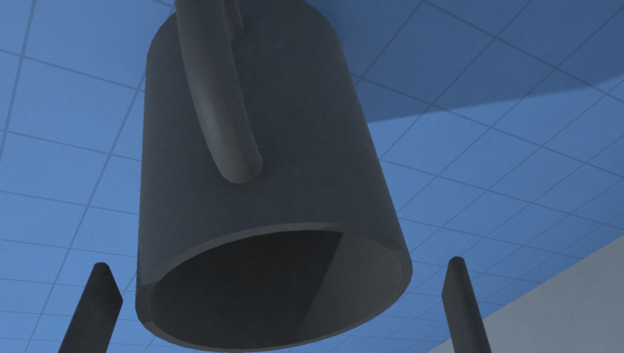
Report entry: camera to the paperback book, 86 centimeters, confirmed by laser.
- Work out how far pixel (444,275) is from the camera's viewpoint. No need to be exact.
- 36 centimeters.
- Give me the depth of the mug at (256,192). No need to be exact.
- 12 centimeters.
